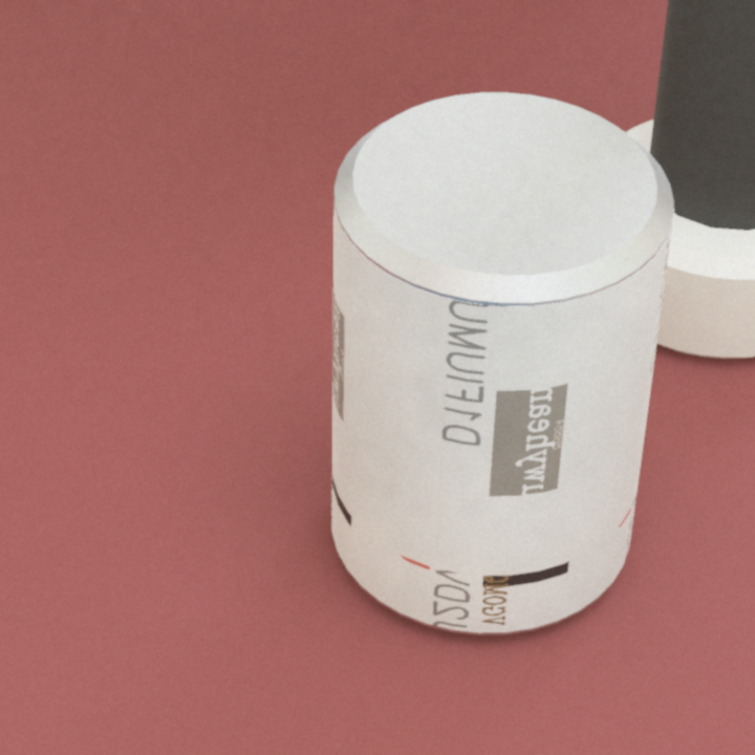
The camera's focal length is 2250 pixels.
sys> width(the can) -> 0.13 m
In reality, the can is 0.13 m wide.
